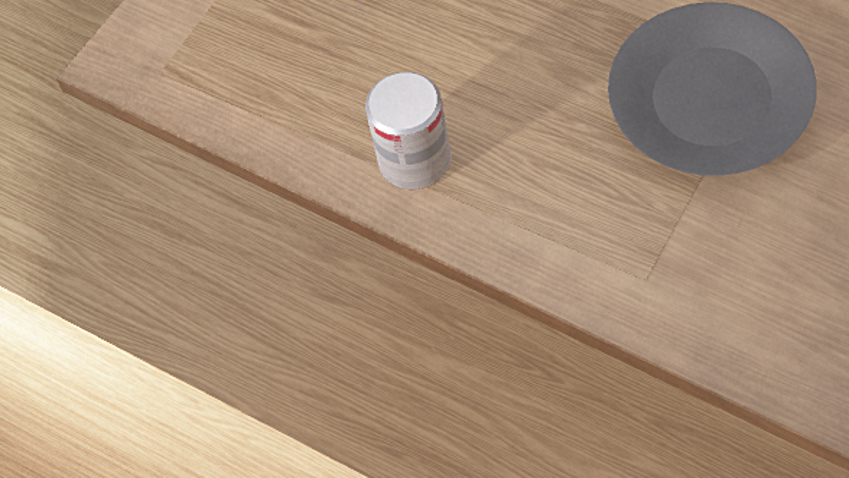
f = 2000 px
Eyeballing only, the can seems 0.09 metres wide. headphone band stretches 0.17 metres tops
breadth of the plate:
0.21 metres
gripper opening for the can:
0.07 metres
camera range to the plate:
2.08 metres
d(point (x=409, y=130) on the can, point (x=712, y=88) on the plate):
0.33 metres
